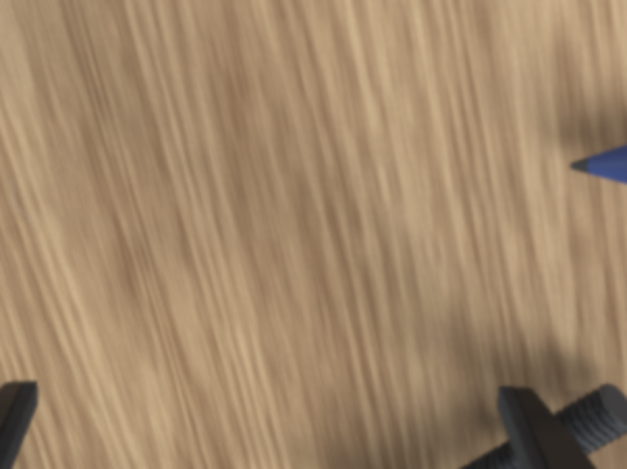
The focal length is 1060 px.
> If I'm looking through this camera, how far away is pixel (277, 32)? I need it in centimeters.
16 centimetres
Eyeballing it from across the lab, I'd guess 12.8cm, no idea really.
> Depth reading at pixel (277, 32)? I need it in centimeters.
16 centimetres
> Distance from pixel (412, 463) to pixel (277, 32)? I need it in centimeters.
8.1 centimetres
